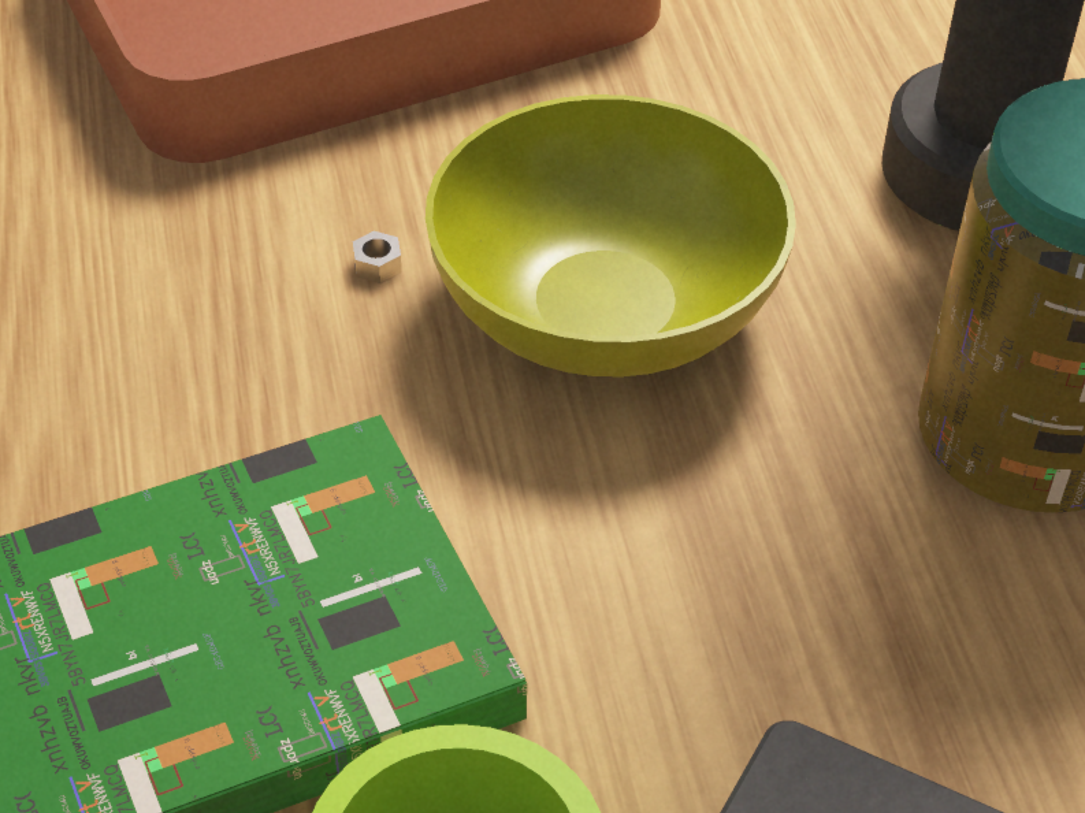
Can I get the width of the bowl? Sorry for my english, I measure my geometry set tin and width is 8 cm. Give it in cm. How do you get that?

Depth ≈ 78.0 cm
Endpoints: (428, 235), (792, 235)
Size in the image = 792 - 428 = 364 px
Focal length ≈ 1960 px
True size = depth × size in the image / focal length = 78.0 × 364 / 1960 = 14.5 cm
